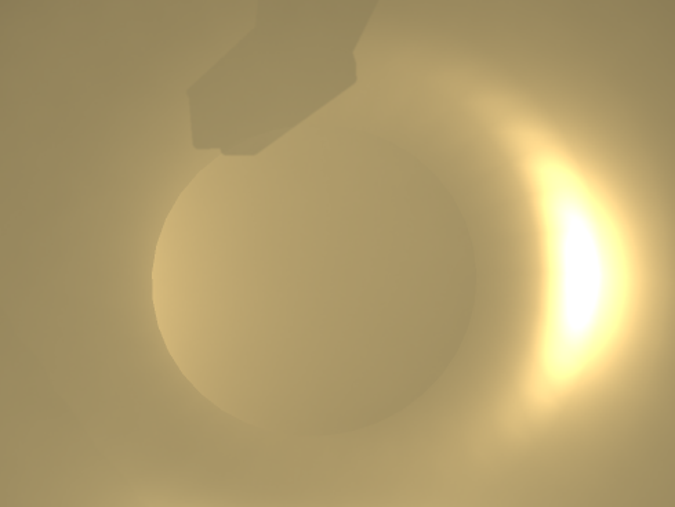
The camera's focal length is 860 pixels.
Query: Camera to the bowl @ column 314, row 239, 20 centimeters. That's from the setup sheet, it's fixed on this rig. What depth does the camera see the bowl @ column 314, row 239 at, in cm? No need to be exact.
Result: 20 centimeters.
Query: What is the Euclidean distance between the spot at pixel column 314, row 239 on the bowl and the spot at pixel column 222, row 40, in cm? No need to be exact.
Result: 5 centimeters.
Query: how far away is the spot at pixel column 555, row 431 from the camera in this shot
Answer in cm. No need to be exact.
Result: 21 centimeters.
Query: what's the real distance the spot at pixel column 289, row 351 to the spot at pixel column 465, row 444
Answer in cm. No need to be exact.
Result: 5 centimeters.
